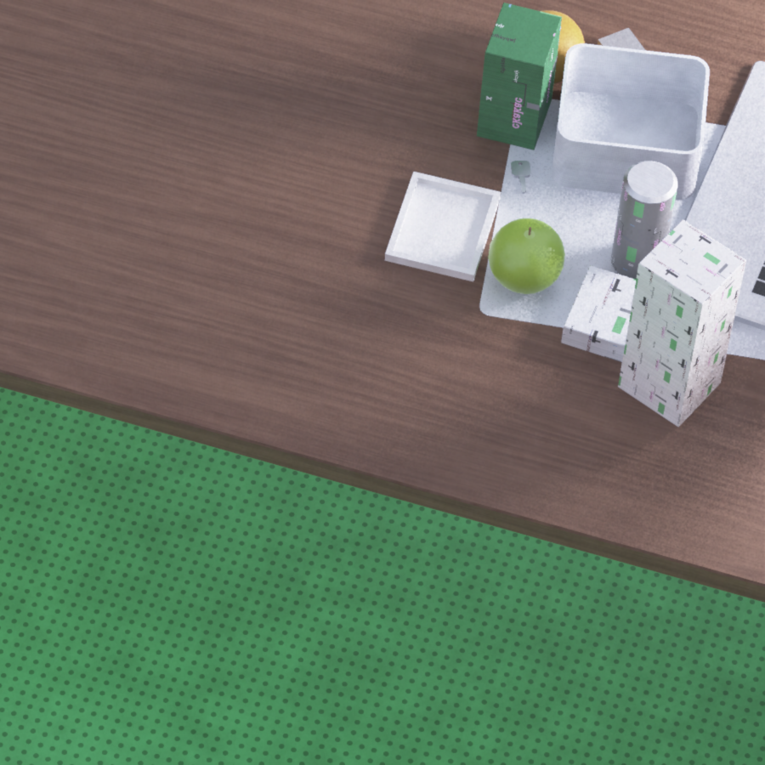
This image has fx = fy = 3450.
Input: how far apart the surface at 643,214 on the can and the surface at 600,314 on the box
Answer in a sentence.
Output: It comes to 0.11 m.
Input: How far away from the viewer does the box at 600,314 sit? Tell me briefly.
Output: Around 3.4 m.
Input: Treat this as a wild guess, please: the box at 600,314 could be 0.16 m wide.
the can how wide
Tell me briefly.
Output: Looks like 0.05 m.
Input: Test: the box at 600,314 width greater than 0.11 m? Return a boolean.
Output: false
